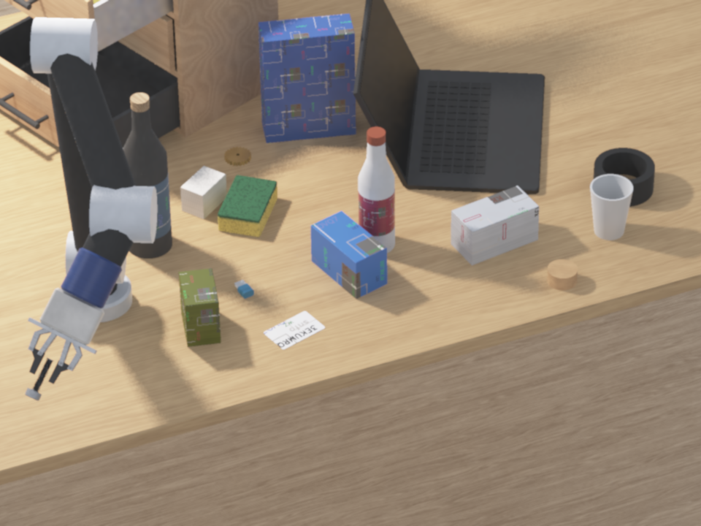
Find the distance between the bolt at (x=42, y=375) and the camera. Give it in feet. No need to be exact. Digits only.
14

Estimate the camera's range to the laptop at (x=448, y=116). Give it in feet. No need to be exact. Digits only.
17

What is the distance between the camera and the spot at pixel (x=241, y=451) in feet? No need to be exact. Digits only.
18

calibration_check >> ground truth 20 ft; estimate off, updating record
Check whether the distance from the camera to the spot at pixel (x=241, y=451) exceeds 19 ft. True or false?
true

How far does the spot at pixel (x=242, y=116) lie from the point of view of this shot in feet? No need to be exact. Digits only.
18

